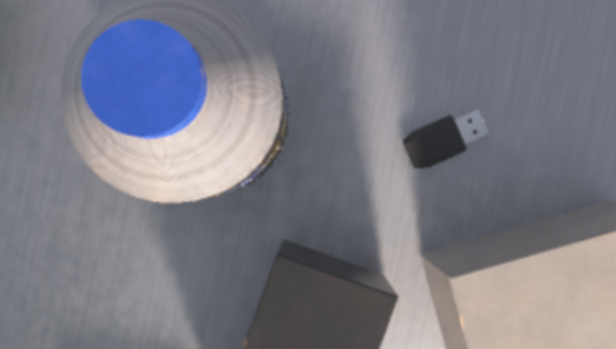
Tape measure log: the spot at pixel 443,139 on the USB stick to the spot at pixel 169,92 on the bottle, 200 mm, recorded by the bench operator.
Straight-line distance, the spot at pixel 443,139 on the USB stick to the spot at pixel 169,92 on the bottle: 200 mm.
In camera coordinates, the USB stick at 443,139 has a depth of 425 mm.
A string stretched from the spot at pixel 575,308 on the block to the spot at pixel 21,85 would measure 285 mm.
